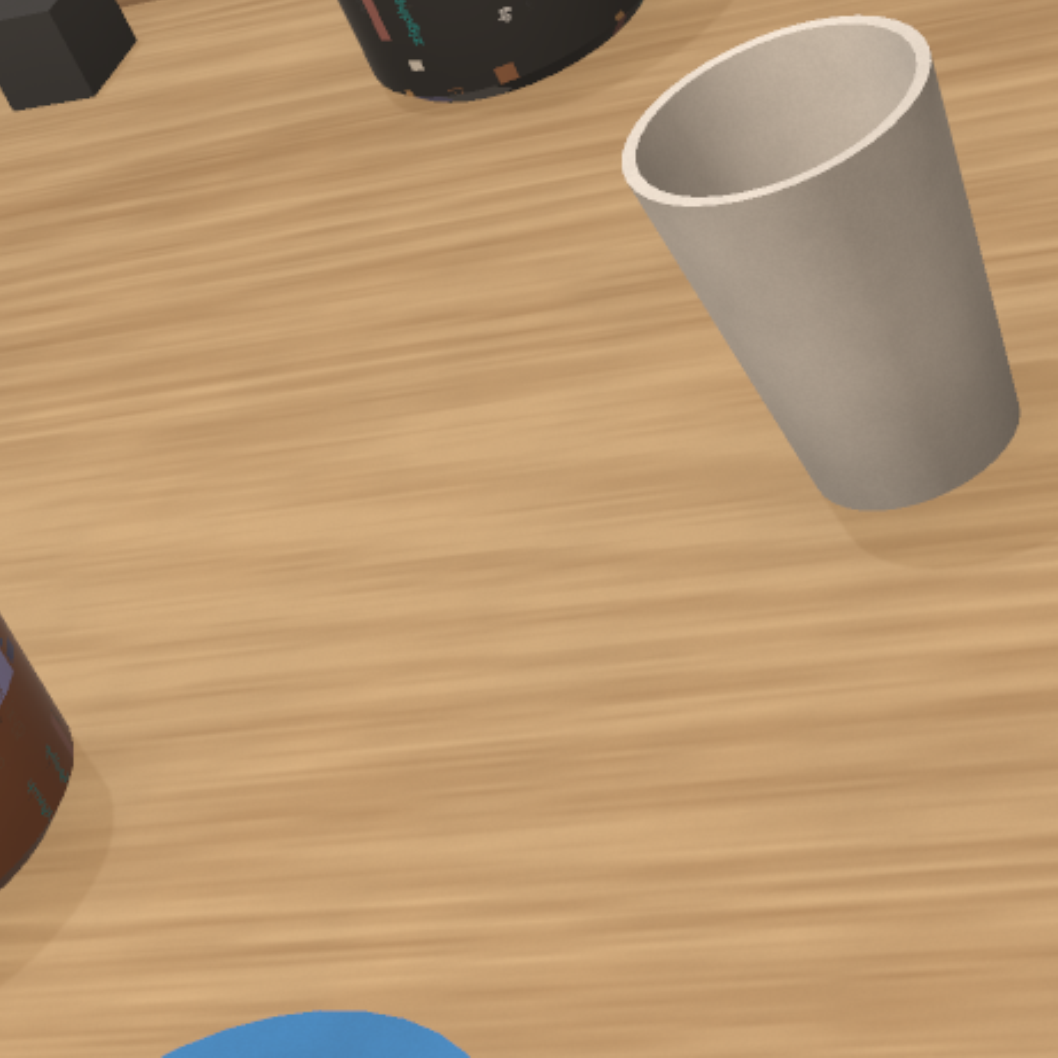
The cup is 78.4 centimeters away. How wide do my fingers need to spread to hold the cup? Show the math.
Distance from the camera = 78.4 cm (your figure)
Edge pixels: (703, 304), (974, 233)
Size in pixels = sqrt((974 - 703)**2 + (304 - 233)**2) = 280 px
Focal length ~ 3740 px
True size = distance from the camera * size in pixels / focal length = 78.4 * 280 / 3740 = 5.9 cm
